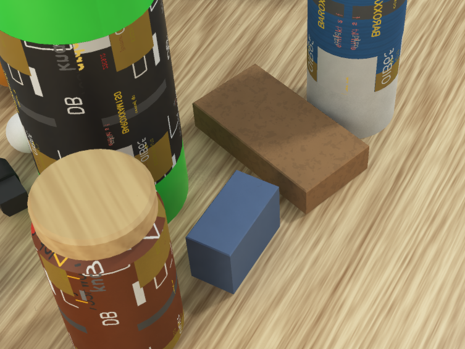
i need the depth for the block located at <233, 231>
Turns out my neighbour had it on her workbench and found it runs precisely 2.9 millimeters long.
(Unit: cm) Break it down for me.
2.9 millimeters can't be right, so I'll go by the picture.
Real size ≈ 6.9 cm
Endpoints: (200, 279), (266, 181)
Apparent size = sqrt((266 - 200)^2 + (279 - 181)^2) = 118 px
Focal length ≈ 900 px
Depth = focal length * real size / apparent size = 900 * 6.9 / 118 = 52.6 cm
